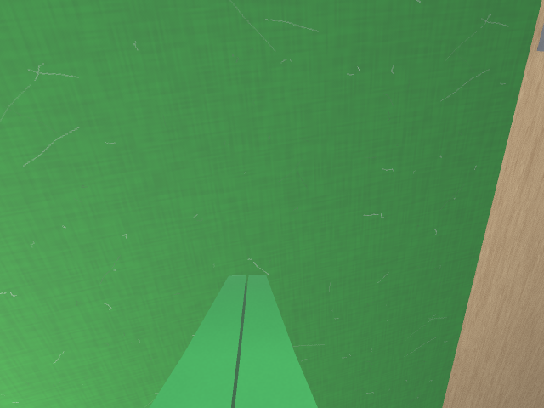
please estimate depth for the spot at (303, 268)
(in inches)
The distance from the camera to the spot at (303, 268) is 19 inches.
Relative to the camera, the spot at (303, 268) sits at a depth of 19 inches.
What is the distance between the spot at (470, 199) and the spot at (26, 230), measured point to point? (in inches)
The vector from the spot at (470, 199) to the spot at (26, 230) has a length of 21.7 inches.
